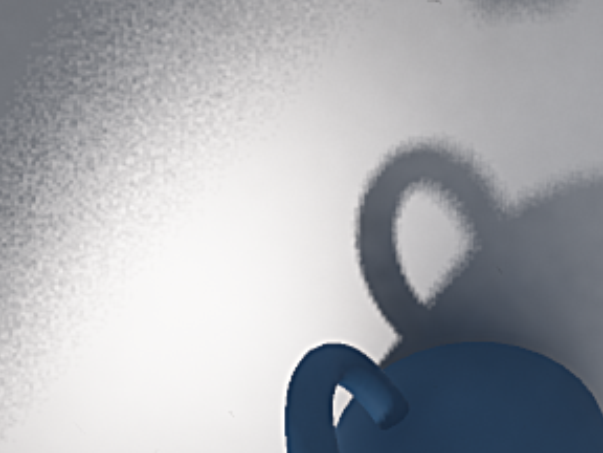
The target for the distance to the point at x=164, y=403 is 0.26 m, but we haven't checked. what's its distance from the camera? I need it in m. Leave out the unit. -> 0.227
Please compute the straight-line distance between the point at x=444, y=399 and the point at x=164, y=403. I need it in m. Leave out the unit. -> 0.086
